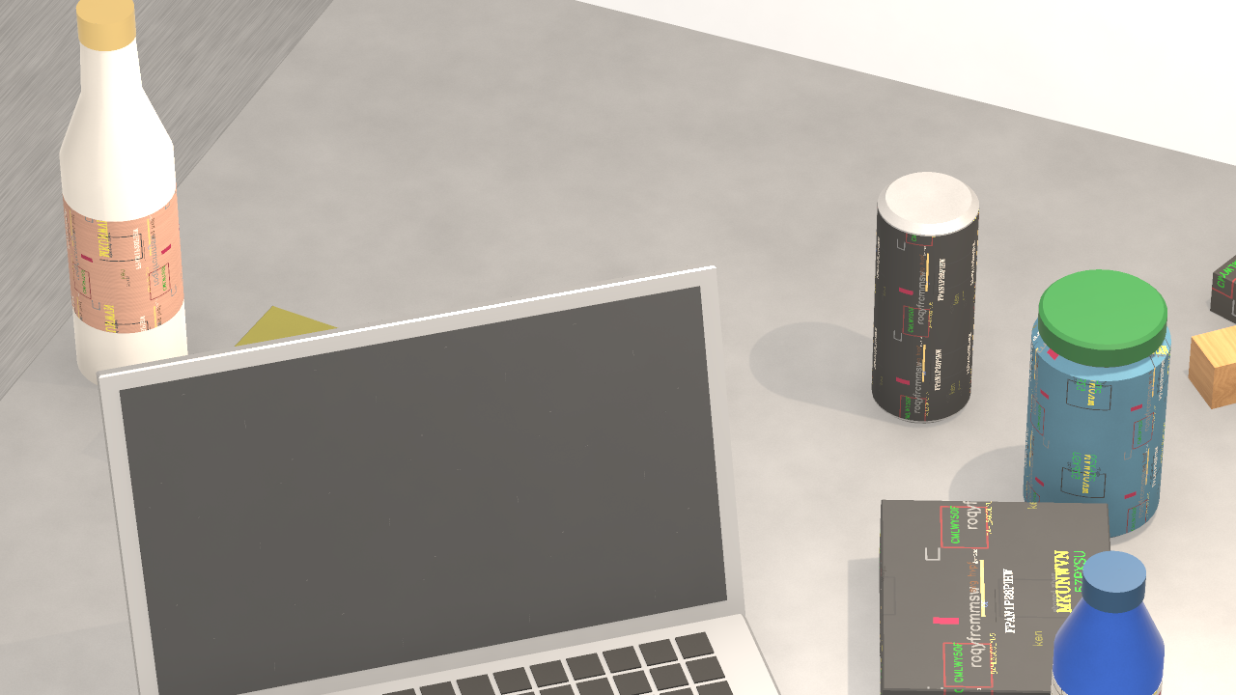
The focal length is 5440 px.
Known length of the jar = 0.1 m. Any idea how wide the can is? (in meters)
Roughly 0.04 m.
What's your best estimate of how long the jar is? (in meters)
0.1 m.
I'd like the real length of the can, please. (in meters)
Roughly 0.12 m.
